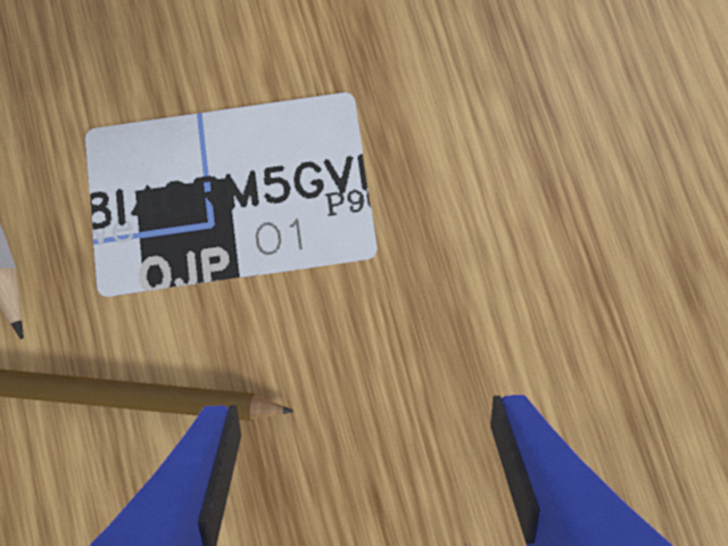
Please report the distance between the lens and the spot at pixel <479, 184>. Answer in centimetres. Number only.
18
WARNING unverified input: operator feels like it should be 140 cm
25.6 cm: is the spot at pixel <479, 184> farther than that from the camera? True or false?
false
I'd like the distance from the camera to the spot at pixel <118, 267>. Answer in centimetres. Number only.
17.6
